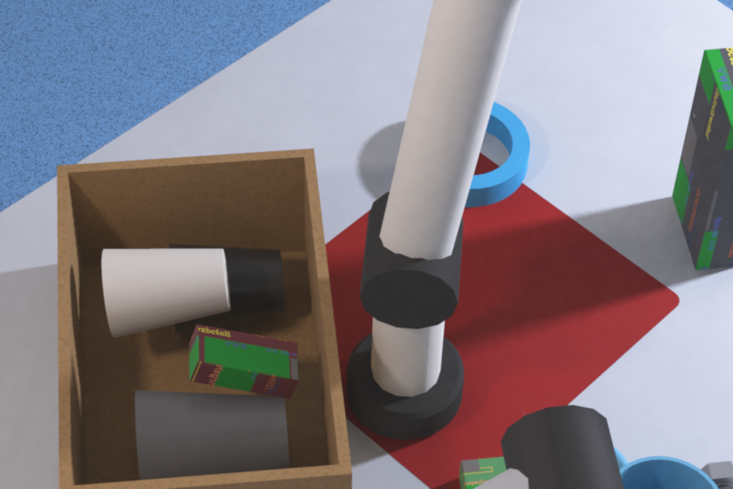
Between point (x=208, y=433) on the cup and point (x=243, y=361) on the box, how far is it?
~2.3 in
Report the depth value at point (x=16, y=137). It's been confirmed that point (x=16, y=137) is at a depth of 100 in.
100 in
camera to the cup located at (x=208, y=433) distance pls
~52.2 in
